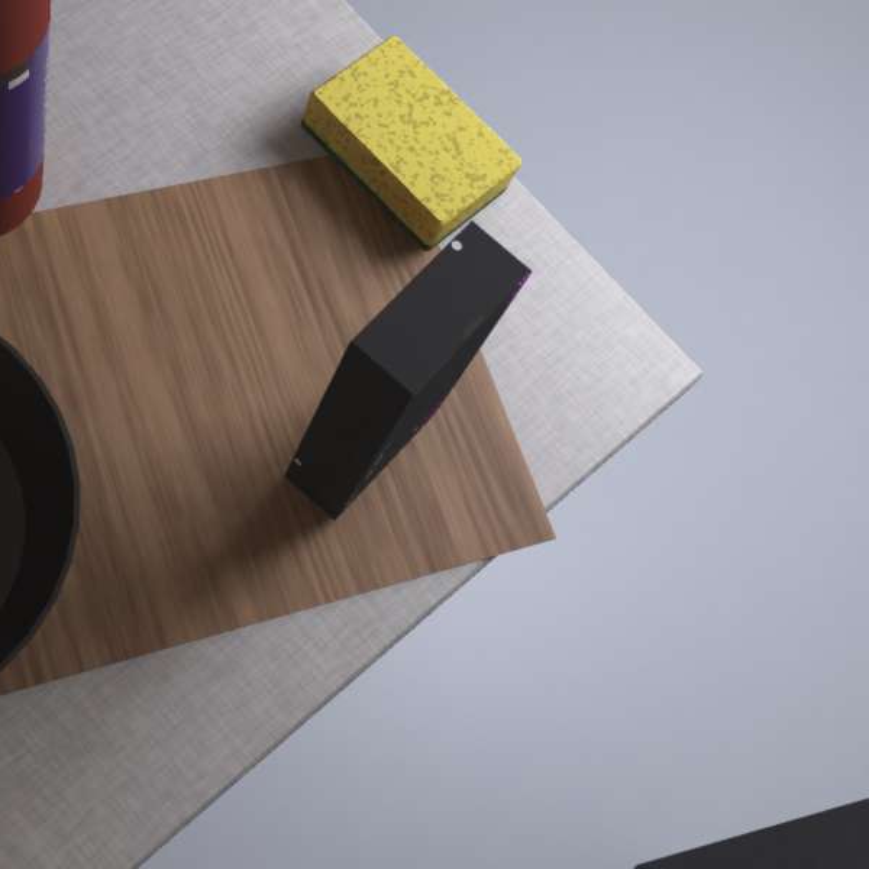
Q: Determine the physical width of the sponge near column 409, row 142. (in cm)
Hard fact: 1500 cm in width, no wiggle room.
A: About 8 cm, going by the photo. Is 1500 cm a typo?
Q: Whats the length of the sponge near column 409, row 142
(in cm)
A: Approximately 11.8 cm
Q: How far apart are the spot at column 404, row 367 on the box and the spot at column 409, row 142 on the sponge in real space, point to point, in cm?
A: Approximately 25.9 cm
